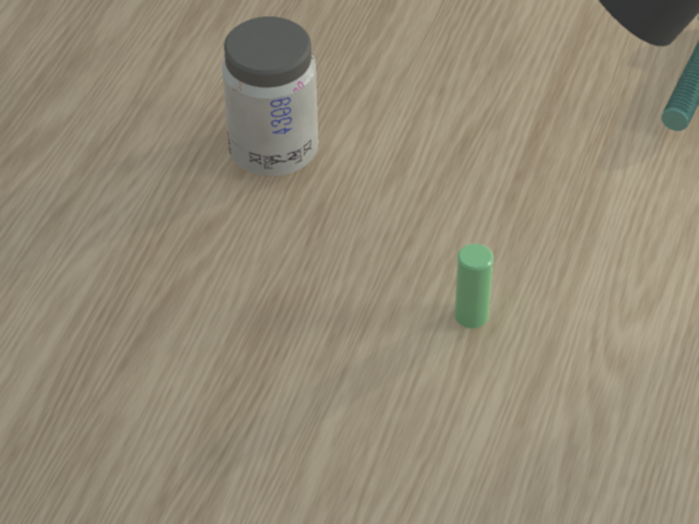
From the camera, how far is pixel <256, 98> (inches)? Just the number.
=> 44.6
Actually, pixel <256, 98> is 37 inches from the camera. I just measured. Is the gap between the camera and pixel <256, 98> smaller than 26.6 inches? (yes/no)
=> no
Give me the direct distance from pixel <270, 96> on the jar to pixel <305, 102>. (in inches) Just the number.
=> 0.9
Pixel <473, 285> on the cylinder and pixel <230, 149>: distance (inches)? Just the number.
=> 7
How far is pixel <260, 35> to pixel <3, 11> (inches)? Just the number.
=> 8.5
